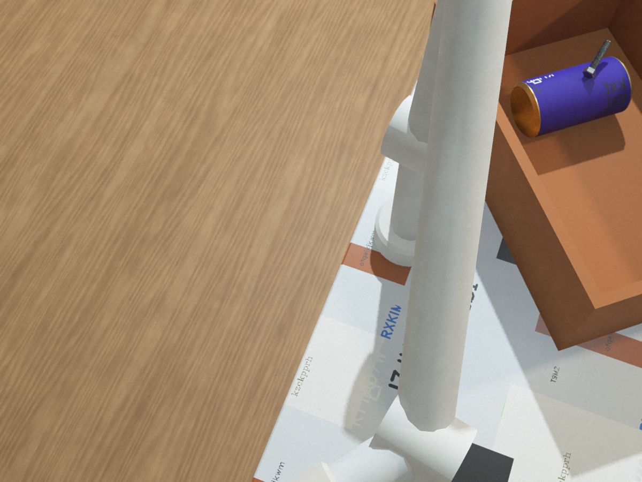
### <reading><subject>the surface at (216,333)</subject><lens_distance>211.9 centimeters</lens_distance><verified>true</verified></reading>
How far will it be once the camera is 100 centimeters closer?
111.9 centimeters

